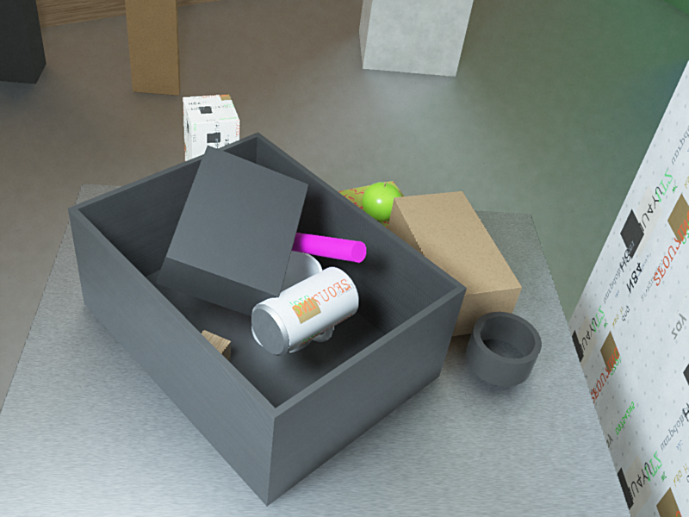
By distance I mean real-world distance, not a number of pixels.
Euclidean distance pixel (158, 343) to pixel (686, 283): 29.6 inches
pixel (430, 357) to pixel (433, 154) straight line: 74.9 inches
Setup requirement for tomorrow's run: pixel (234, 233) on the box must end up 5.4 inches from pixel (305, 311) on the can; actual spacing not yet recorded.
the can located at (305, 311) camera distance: 34.6 inches
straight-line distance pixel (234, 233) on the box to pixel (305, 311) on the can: 4.9 inches
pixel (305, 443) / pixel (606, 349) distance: 28.7 inches
